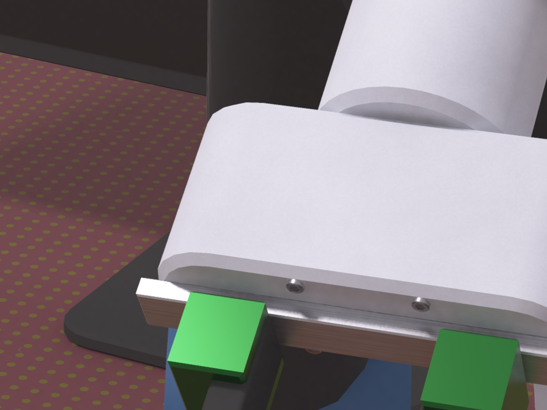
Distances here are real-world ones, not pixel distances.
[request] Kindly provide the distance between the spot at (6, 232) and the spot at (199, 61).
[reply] 20.5 cm
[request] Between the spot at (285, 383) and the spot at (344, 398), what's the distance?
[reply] 3 cm
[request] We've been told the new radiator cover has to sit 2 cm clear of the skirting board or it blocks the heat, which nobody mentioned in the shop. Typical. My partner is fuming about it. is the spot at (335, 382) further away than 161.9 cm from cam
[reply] no
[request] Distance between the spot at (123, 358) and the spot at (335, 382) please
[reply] 34.1 cm
